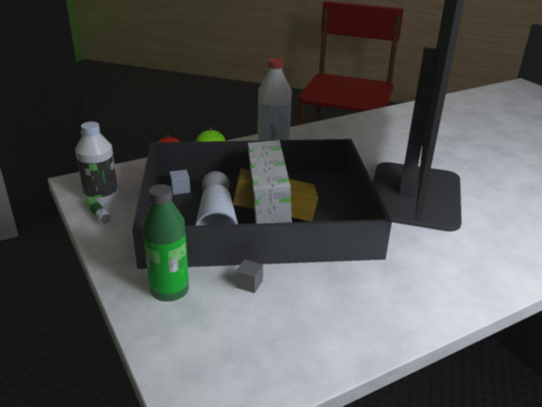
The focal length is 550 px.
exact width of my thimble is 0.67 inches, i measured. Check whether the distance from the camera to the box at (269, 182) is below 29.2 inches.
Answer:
nope
